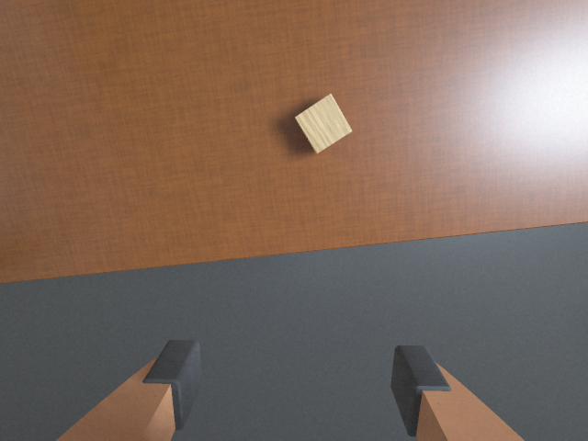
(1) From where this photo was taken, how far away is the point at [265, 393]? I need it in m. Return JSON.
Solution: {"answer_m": 1.316}
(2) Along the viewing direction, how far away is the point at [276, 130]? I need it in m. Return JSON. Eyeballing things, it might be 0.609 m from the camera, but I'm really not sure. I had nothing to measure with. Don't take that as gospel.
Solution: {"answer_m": 0.39}
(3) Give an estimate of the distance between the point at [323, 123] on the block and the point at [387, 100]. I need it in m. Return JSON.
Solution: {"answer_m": 0.088}
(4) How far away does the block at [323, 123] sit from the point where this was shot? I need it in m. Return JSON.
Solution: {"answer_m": 0.356}
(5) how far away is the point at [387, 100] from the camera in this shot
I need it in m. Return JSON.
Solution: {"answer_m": 0.378}
